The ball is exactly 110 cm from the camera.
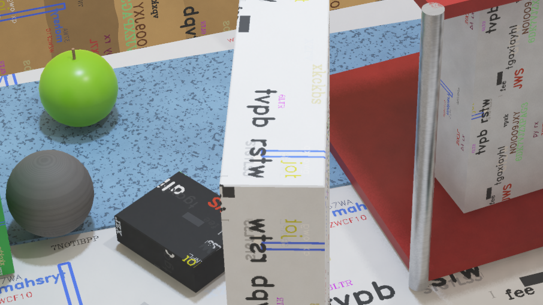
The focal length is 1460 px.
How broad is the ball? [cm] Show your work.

Depth = 110.0 cm (your figure)
Edge pixels: (6, 193), (93, 193)
Size in the image = 93 - 6 = 87 px
Physical size = depth * size in the image / focal length = 110.0 * 87 / 1460 = 6.6 cm
